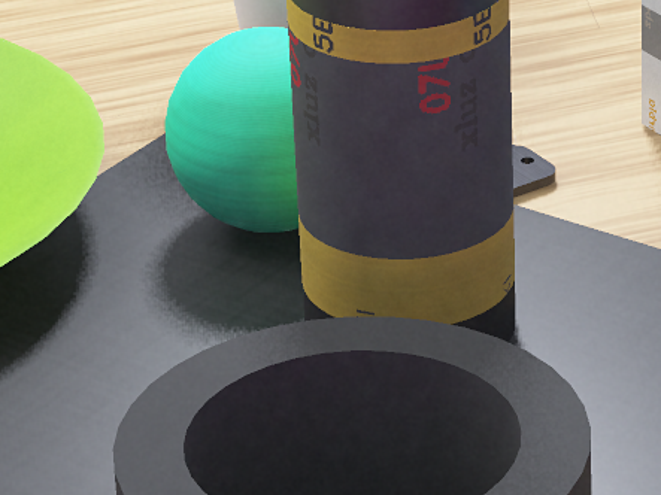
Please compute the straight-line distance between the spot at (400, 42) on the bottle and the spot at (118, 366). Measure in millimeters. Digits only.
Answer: 124
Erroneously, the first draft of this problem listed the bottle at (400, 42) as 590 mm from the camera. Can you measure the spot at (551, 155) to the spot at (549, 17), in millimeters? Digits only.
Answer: 93
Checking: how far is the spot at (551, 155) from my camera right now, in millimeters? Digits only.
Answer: 981
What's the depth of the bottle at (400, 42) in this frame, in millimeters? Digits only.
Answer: 828
